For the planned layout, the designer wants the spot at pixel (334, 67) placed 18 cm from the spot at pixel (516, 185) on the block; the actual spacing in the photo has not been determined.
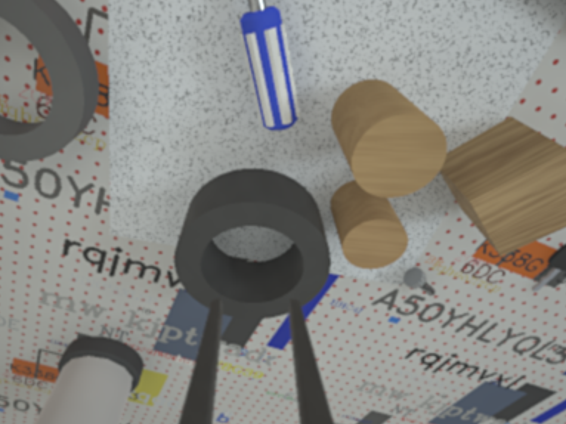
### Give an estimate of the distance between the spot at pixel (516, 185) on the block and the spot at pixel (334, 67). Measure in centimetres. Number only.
13

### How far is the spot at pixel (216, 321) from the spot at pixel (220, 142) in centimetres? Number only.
18.8

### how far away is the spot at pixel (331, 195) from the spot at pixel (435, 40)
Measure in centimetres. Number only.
12.4

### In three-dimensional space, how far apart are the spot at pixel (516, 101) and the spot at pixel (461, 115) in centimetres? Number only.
3.5

